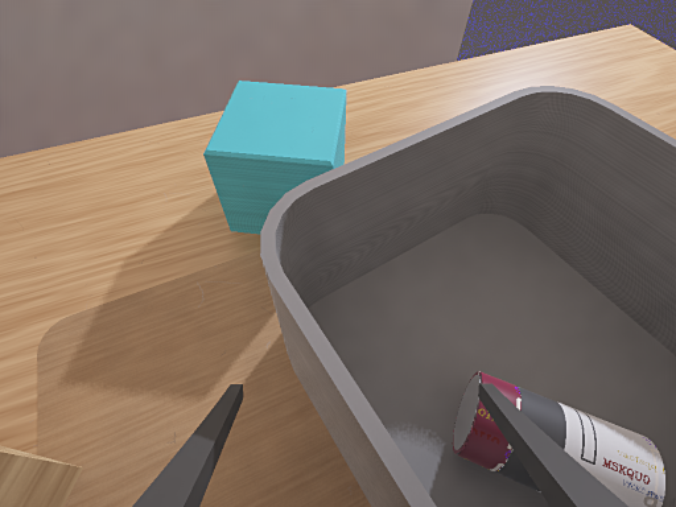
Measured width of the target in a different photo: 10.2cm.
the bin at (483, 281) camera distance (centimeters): 20.3
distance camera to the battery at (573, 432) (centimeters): 13.1
